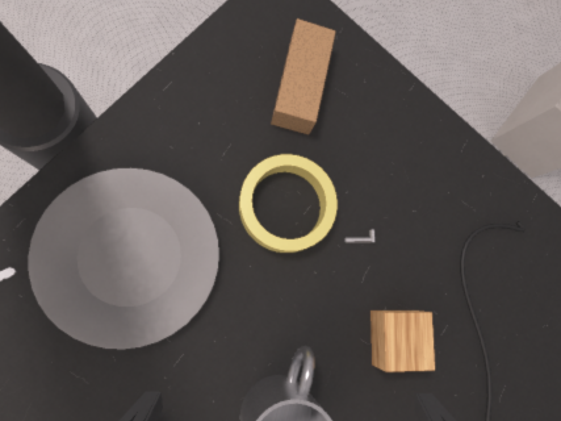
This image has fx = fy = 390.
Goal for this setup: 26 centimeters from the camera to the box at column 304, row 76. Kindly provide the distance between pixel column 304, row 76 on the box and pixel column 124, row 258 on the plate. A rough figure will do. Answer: 26 centimeters
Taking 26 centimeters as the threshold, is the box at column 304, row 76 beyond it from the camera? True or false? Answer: true
